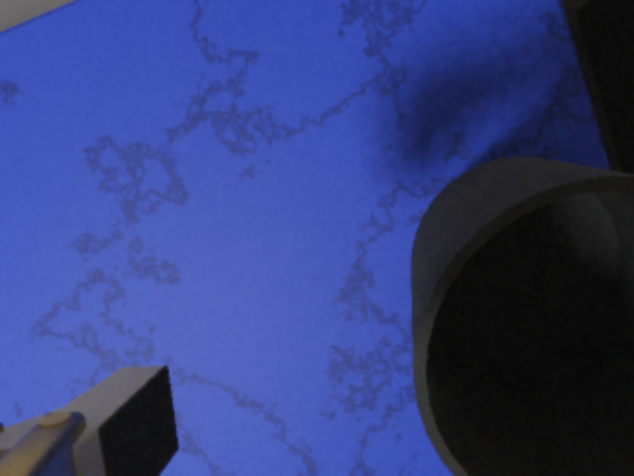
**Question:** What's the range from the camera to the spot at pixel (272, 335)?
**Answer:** approx. 239 mm

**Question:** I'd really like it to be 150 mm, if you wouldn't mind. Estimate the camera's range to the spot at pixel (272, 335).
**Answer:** approx. 239 mm

